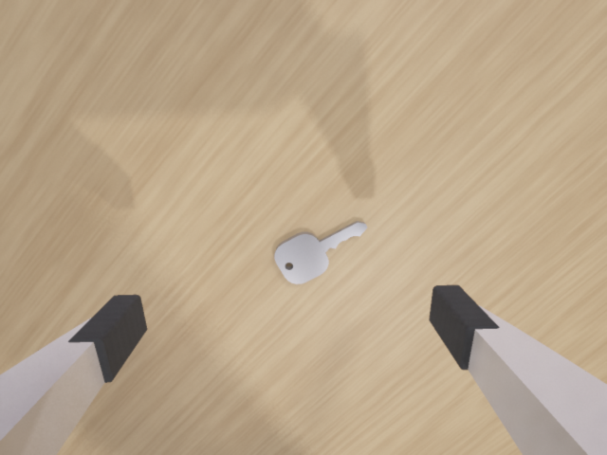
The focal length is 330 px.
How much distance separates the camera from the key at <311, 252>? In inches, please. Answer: Roughly 6.1 inches
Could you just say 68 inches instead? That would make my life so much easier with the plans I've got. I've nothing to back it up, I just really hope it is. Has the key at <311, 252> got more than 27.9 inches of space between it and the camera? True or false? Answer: False
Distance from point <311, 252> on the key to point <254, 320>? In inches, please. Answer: Roughly 1.9 inches
